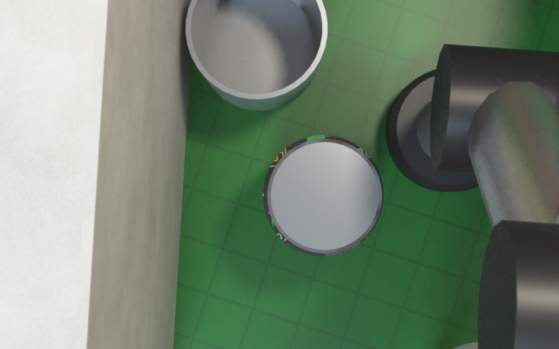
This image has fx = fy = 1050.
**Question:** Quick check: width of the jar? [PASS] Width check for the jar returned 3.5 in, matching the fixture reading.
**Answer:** 3.5 in

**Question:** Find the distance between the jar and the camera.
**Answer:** about 29.5 in

